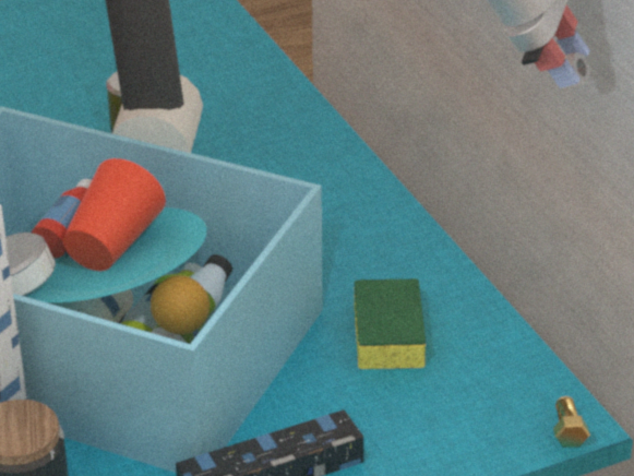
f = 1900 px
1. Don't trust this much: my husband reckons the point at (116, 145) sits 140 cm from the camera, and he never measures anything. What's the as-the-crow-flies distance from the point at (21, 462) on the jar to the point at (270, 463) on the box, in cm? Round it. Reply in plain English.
Straight-line distance, the point at (21, 462) on the jar to the point at (270, 463) on the box: 25 cm.
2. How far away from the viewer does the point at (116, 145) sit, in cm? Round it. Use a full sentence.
In camera coordinates, the point at (116, 145) has a depth of 211 cm.
